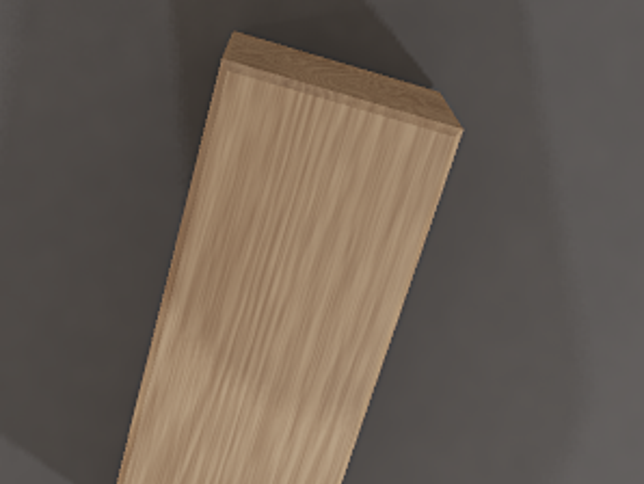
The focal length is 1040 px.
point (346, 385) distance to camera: 8 inches
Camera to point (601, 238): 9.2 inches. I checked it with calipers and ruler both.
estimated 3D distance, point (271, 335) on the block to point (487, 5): 3.2 inches
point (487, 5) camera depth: 8.5 inches
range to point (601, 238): 9.2 inches
